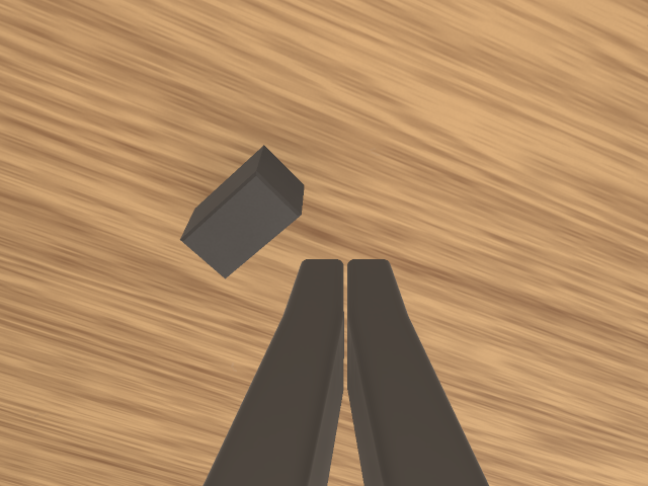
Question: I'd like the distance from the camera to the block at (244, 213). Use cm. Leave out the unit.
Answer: 18.1

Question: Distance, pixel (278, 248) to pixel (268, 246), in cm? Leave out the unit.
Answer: 0.4

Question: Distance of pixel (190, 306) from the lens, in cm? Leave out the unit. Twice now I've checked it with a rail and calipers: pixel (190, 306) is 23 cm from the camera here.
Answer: 23

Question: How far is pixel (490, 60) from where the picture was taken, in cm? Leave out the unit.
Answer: 18.6

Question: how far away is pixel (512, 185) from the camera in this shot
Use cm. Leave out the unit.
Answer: 20.5

